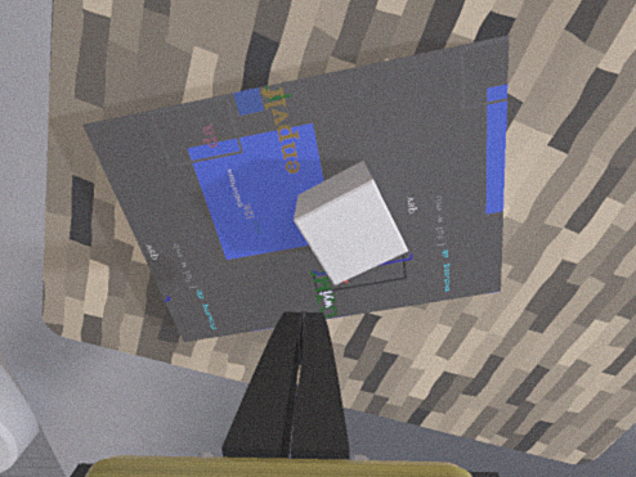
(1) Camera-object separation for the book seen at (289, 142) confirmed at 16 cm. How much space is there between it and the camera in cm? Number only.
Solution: 16
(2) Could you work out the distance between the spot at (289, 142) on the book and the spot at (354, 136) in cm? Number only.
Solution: 3
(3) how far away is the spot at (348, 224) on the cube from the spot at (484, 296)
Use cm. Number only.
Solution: 13
